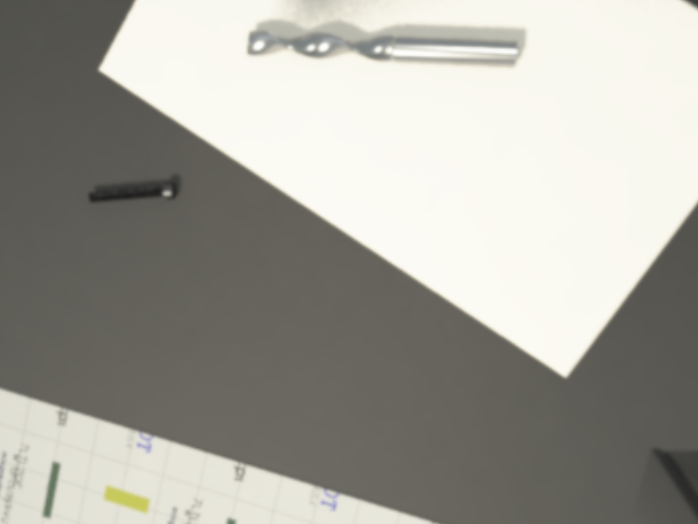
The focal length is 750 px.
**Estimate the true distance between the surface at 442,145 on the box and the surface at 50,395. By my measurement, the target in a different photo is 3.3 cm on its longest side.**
Roughly 18.5 cm.

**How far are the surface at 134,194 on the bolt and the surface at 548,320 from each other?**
Roughly 15.3 cm.

